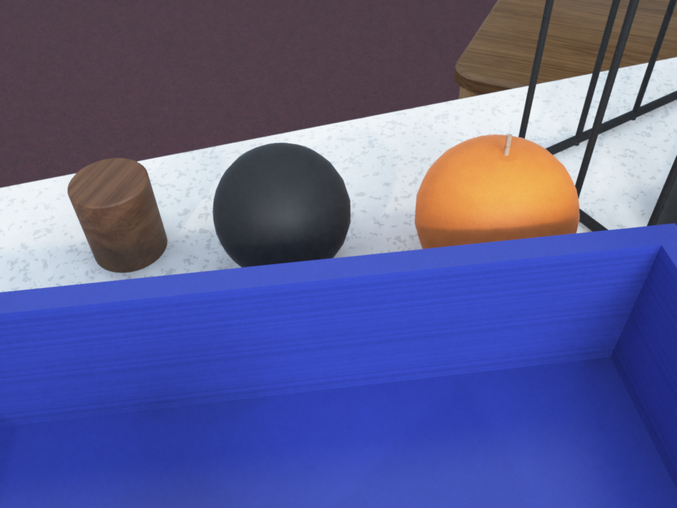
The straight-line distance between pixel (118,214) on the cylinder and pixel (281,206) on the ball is 0.087 meters.
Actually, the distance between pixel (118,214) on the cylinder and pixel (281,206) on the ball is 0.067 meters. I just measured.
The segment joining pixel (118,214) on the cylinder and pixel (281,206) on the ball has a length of 0.067 meters.
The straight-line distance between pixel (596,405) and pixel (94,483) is 0.164 meters.
